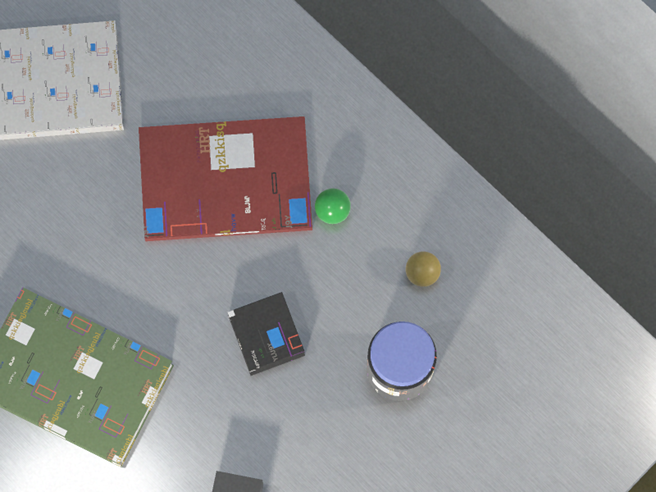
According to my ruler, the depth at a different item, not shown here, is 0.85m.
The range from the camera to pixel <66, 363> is 2.95m.
